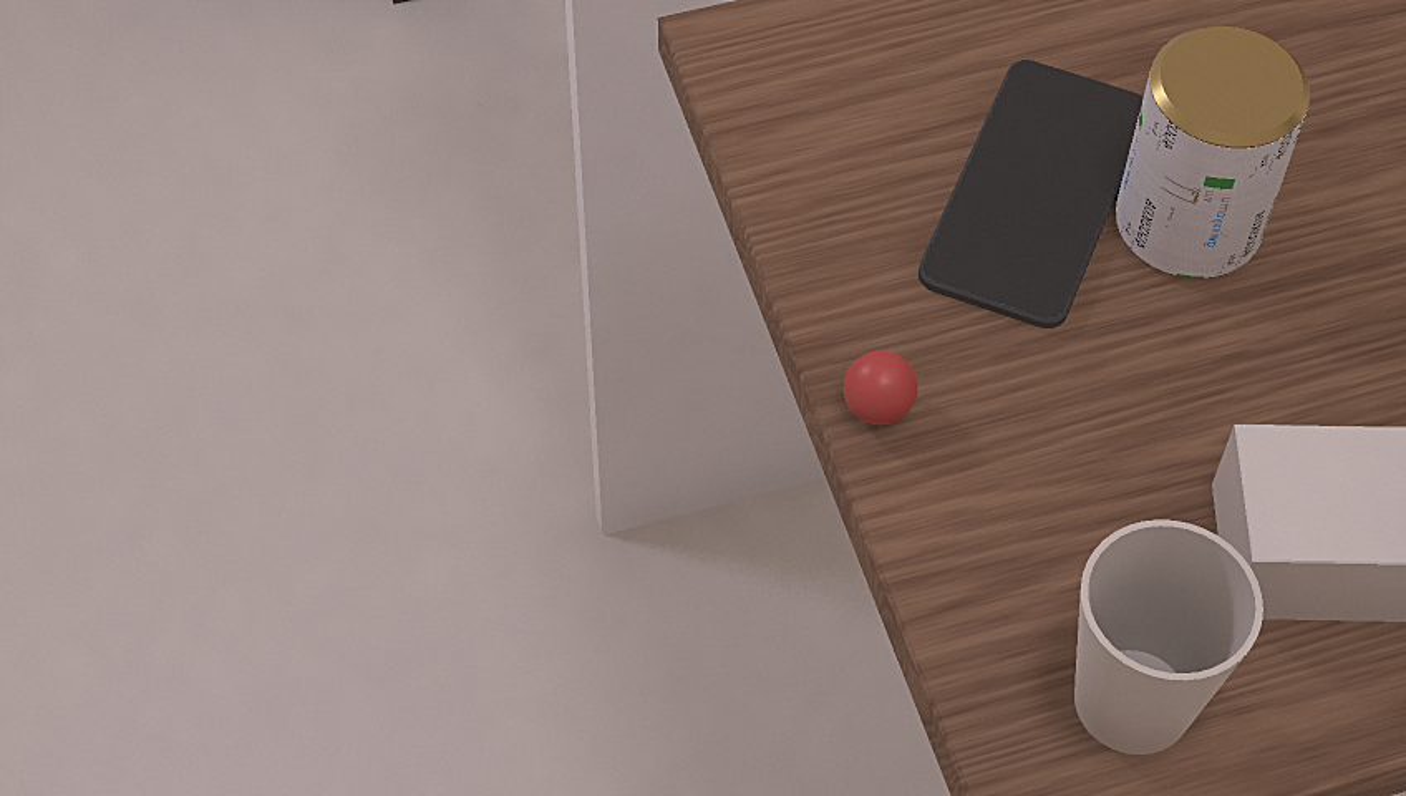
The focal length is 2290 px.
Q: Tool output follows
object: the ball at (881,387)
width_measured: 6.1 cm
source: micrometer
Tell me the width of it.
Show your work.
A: True span = 6.1 cm, as given
So the width is 6.1 cm.
